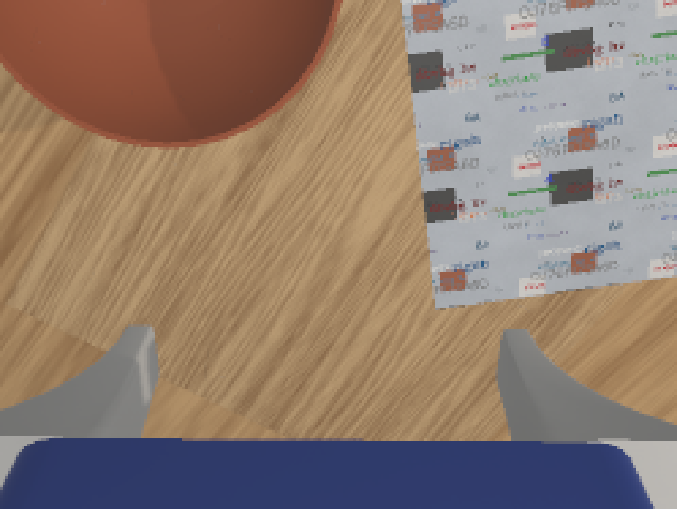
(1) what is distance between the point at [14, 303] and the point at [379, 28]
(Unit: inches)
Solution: 10.9 in
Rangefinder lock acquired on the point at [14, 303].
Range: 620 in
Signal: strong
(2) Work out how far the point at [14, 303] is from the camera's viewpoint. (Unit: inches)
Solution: I think there's been a mix-up: it looks like 18.8 in, not 620 in.
